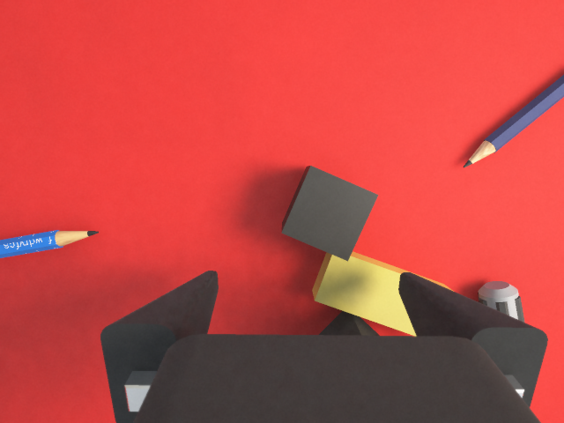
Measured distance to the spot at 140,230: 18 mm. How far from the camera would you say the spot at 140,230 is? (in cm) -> That 18 mm doesn't fit this picture. I'd estimate 17.9 centimetres.
